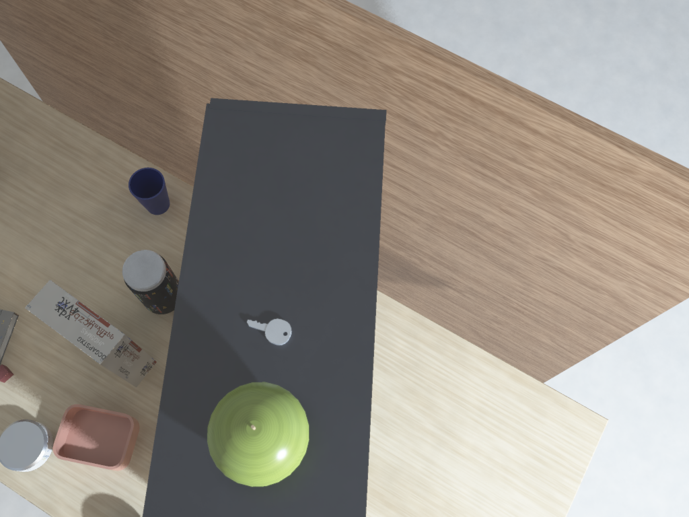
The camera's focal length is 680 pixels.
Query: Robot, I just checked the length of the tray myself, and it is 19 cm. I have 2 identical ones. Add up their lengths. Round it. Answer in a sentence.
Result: It works out to 38 cm.
